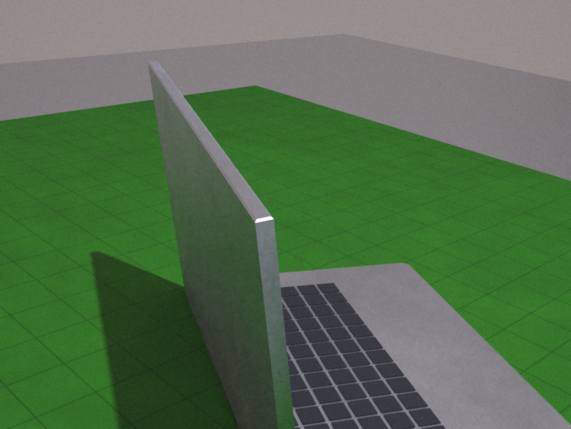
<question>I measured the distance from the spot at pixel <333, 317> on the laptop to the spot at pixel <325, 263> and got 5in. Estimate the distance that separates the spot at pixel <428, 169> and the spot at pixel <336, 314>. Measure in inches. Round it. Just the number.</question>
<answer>18</answer>
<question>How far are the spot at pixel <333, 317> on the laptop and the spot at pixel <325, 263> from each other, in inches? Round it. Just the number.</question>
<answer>5</answer>
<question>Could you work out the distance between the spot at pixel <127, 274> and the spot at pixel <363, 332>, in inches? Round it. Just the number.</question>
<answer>9</answer>
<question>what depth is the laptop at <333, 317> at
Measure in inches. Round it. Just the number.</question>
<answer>24</answer>
